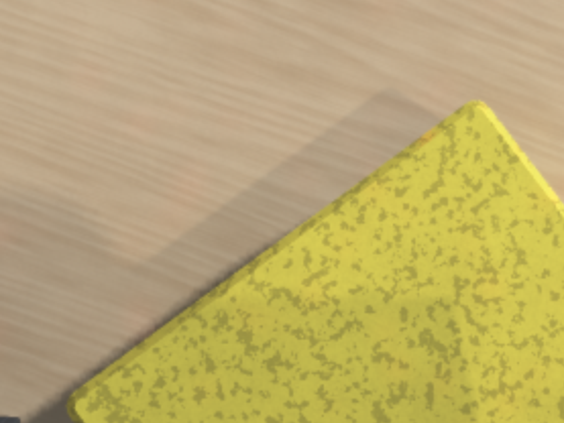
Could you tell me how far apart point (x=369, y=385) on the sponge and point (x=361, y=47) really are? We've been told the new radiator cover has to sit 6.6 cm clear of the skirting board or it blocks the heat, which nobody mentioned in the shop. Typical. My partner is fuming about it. 8.2 cm.
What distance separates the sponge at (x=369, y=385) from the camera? 18.7 cm.
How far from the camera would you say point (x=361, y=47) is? 22.8 cm.
